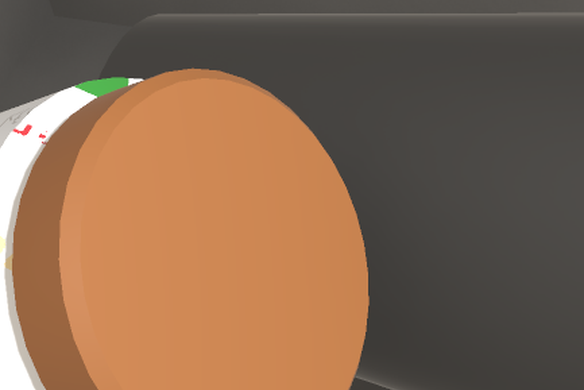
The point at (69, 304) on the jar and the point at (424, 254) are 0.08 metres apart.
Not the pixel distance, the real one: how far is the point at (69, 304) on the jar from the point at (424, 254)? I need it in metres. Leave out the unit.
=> 0.08
